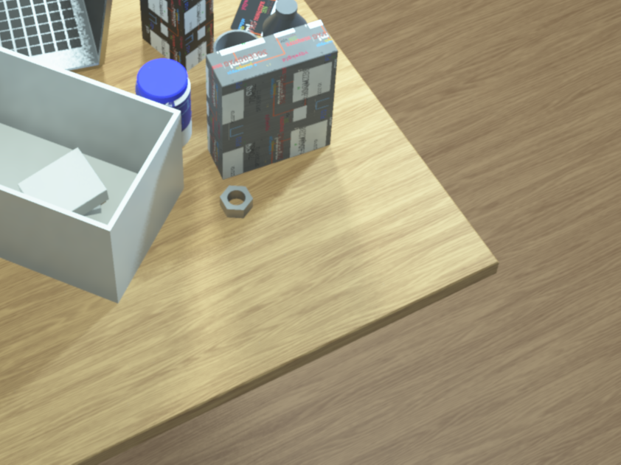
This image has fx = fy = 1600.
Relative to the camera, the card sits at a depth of 236 cm.
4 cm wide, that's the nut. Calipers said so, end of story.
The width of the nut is 4 cm.
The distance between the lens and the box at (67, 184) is 189 cm.
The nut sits 200 cm from the camera.
